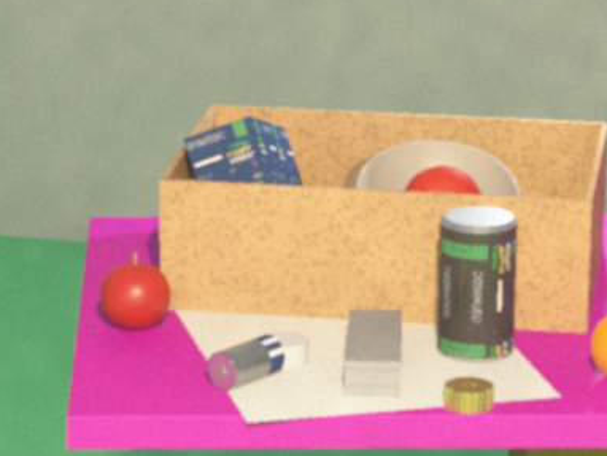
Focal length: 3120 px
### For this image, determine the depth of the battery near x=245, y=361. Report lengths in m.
2.58

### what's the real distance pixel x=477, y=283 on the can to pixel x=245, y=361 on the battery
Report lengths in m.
0.21

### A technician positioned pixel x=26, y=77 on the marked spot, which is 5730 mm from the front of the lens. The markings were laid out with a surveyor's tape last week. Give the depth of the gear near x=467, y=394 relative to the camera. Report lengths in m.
2.53

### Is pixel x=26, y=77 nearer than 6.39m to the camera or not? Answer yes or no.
Yes.

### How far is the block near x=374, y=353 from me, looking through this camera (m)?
2.58

